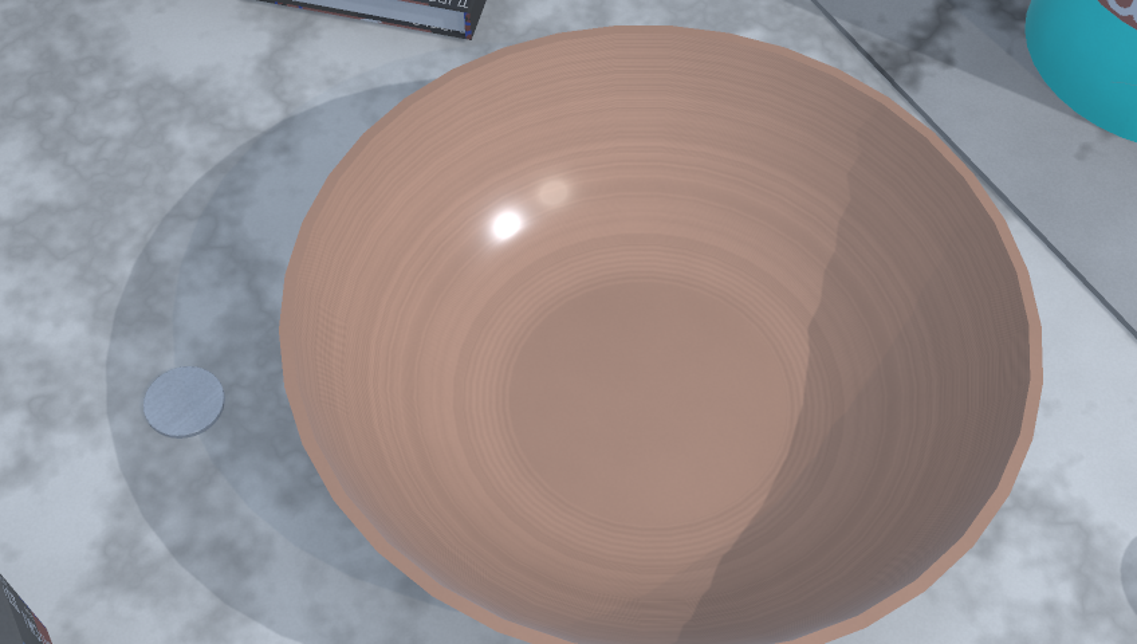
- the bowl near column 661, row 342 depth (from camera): 384 millimetres
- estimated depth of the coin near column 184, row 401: 374 millimetres
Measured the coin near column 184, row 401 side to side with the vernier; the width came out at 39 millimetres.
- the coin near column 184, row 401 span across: 39 millimetres
